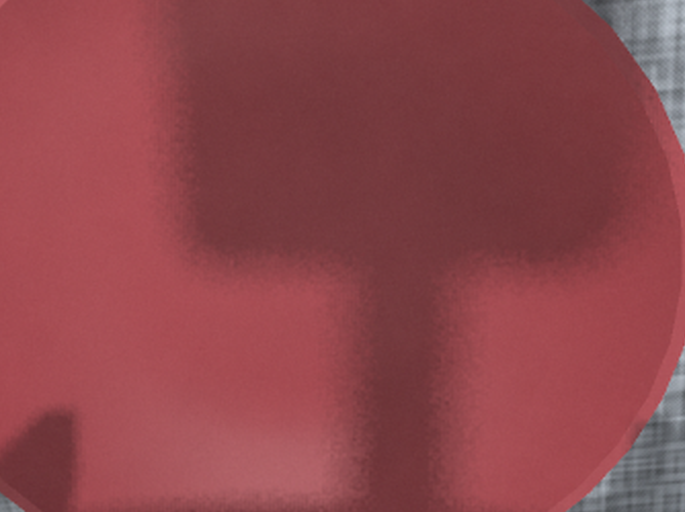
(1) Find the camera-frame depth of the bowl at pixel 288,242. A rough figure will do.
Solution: Roughly 23 centimeters.
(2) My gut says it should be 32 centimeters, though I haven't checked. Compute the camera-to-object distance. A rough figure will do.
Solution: Roughly 23 centimeters.
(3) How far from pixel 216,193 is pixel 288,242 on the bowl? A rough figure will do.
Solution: Roughly 2 centimeters.
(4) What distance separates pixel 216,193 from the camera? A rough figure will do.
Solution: Roughly 23 centimeters.
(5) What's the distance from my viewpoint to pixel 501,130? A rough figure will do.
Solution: Roughly 22 centimeters.
